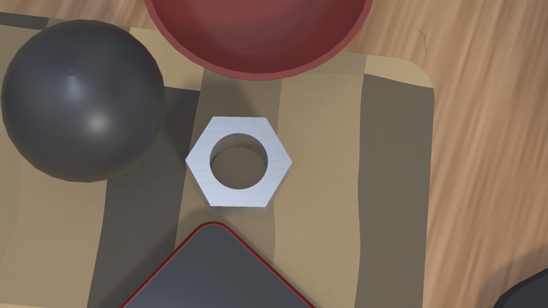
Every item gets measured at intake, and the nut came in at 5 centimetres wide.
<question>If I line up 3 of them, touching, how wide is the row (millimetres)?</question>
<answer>150 mm</answer>
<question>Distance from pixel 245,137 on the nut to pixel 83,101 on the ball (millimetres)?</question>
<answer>91 mm</answer>
